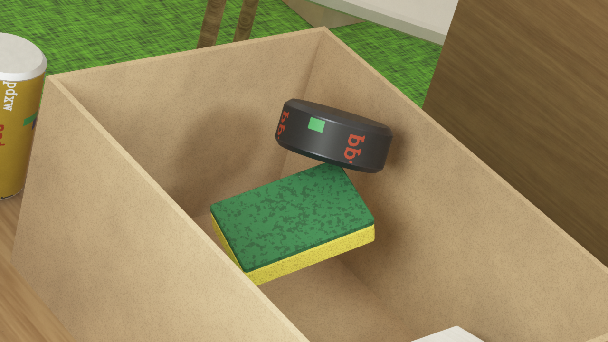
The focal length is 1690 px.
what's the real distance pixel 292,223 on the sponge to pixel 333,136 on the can 0.07 meters or so.
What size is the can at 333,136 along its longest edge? Looks like 0.08 meters.
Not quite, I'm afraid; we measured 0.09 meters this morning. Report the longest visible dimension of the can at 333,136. 0.09 meters, as you mentioned.
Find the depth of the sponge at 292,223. That's 1.33 meters.
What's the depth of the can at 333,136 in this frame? Depth: 1.32 meters.
